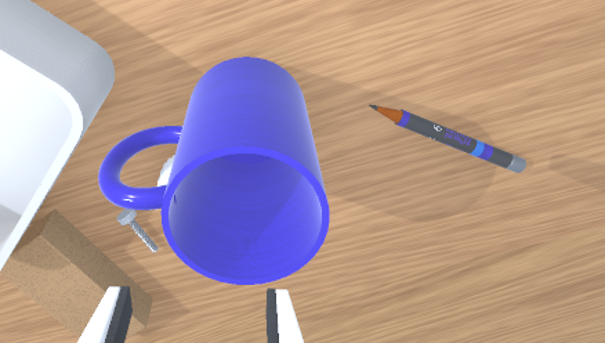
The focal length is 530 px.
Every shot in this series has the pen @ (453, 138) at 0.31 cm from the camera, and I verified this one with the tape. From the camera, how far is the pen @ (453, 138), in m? I think there's been a mix-up: it looks like 0.311 m, not 0.31 cm.
